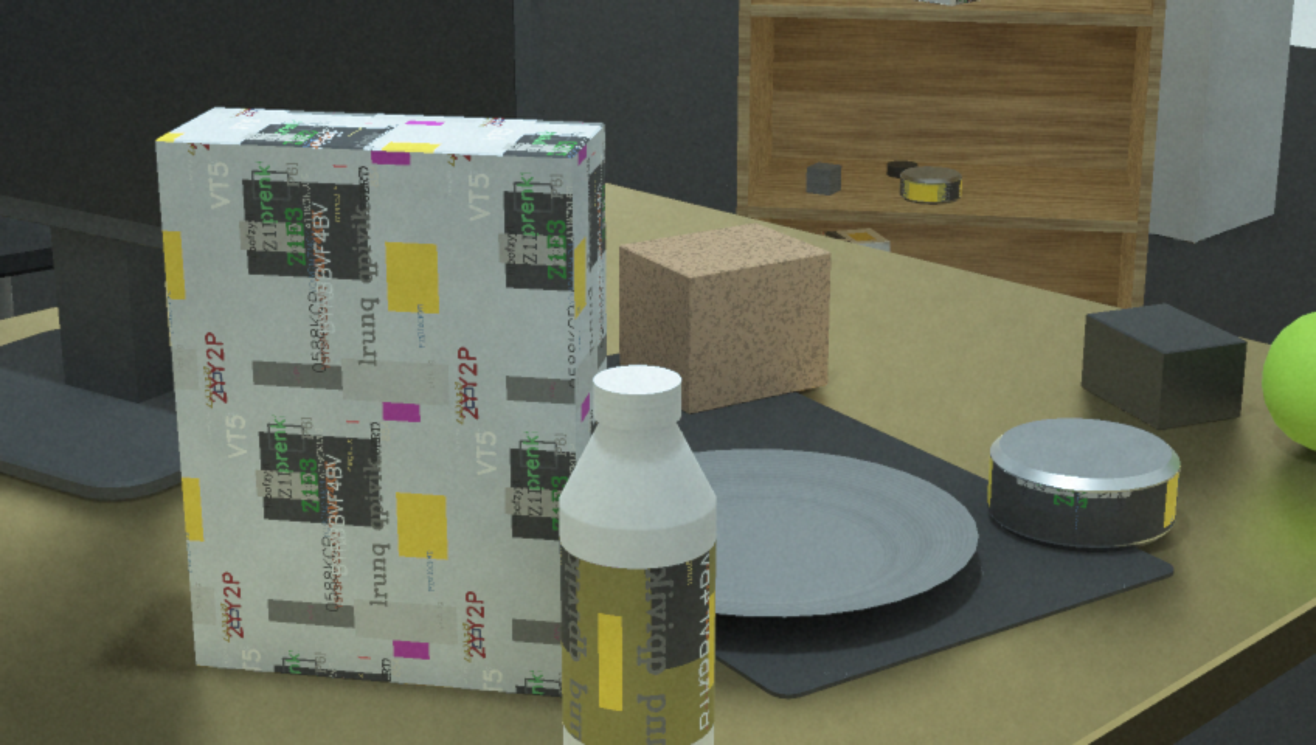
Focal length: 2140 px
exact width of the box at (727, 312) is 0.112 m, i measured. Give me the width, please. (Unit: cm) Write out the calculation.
Actual size ≈ 11.2 cm (your figure)
There's nothing to calculate: the width is 11.2 cm.
